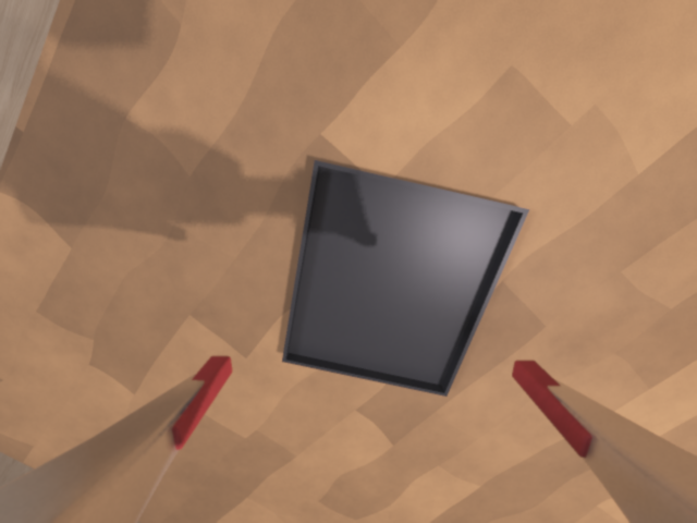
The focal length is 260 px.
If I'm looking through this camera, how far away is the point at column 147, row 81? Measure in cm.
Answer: approximately 17.3 cm
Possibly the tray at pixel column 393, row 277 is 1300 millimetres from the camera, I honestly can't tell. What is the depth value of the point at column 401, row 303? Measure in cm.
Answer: approximately 21.2 cm
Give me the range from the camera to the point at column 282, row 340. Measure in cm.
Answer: approximately 23.3 cm
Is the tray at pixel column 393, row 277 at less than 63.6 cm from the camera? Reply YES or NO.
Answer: YES
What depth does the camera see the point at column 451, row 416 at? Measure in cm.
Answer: approximately 25.2 cm
